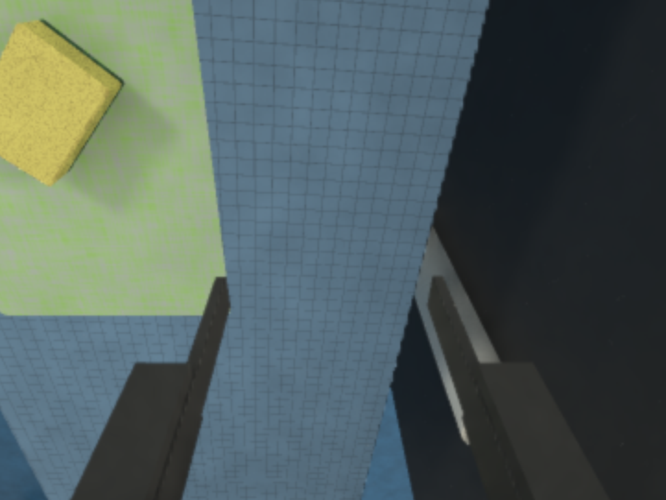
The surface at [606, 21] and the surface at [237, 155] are 0.411 m apart.
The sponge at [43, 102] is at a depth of 0.288 m.
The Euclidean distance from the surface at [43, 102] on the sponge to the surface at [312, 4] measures 0.208 m.
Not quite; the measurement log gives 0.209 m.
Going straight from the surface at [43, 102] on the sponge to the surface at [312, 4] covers 0.209 m.
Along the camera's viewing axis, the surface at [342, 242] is 0.411 m out.
